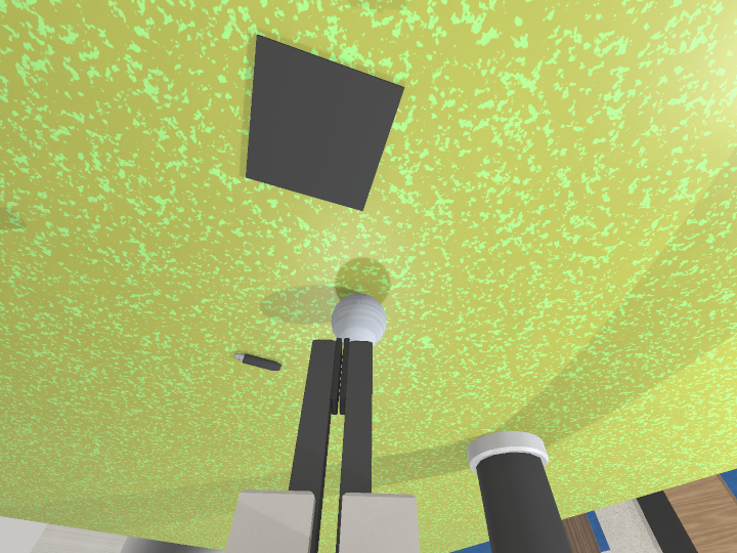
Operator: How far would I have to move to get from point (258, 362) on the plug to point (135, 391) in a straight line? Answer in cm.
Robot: approximately 15.7 centimeters
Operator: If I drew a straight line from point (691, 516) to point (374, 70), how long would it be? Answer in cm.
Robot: approximately 208.7 centimeters
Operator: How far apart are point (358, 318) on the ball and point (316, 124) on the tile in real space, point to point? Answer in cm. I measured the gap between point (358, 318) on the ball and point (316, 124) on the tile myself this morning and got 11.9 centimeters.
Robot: 11.9 centimeters
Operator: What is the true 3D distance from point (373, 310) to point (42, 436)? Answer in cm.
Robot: approximately 49.2 centimeters
